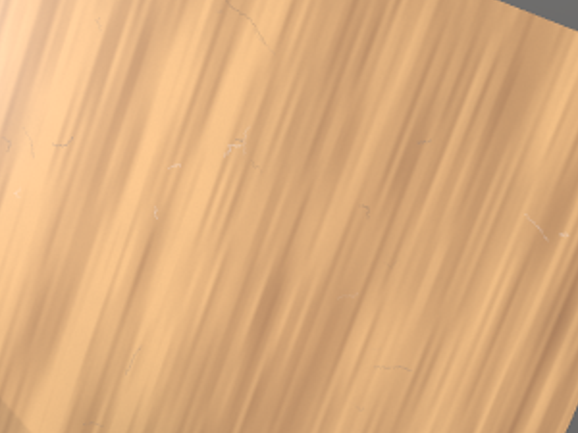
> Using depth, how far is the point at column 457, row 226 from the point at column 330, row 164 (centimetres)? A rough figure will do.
4 cm
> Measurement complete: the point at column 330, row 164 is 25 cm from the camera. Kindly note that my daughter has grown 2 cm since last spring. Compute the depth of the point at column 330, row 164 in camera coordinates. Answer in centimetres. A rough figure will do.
25 cm
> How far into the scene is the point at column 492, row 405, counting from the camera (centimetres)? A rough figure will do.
26 cm
